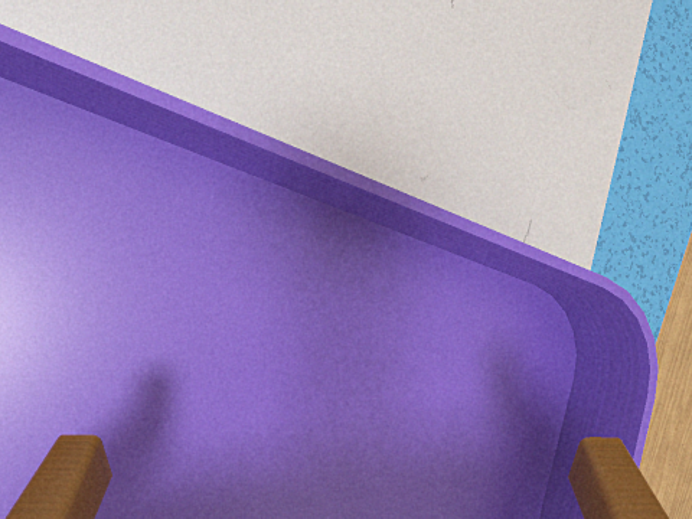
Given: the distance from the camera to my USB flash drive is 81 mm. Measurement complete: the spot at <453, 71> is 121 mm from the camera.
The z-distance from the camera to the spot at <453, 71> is 121 mm.
